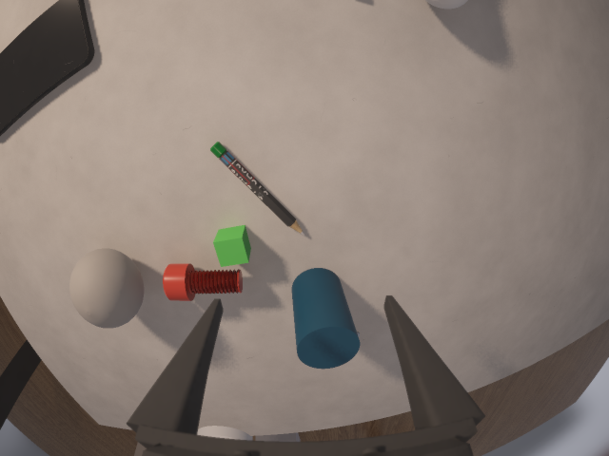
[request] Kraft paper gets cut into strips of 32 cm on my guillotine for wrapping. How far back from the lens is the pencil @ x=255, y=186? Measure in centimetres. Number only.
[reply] 20.6
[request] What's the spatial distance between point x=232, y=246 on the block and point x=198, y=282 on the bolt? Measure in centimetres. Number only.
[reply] 4.5
